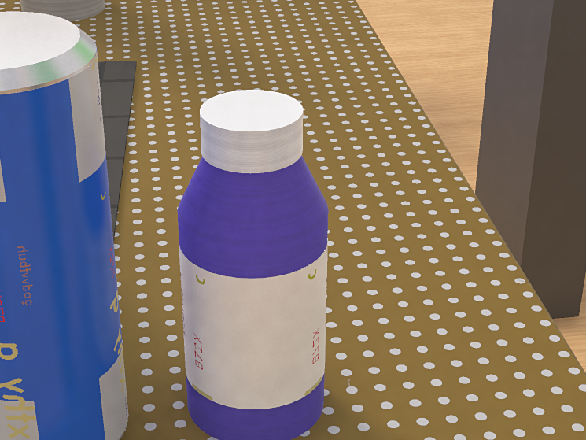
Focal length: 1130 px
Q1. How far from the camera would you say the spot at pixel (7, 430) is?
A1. Approximately 33.3 centimetres.

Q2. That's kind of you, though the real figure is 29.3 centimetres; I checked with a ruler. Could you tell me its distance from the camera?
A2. 29.3 centimetres.

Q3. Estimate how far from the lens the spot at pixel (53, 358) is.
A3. Approximately 28.4 centimetres.

